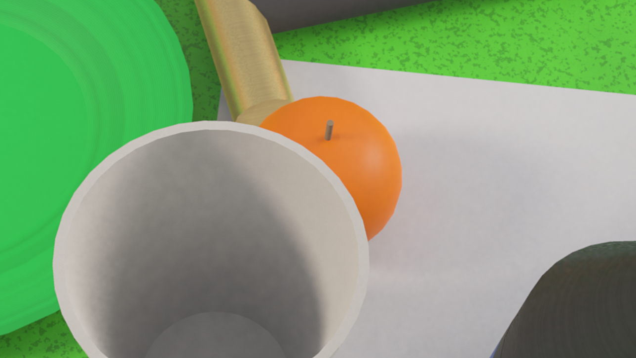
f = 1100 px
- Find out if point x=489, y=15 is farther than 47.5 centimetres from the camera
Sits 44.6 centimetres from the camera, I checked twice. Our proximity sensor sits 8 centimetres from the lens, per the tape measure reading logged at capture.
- nope
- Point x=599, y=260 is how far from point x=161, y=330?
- 17.2 centimetres
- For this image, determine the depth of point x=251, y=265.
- 34.1 centimetres
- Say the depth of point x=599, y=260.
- 23.4 centimetres
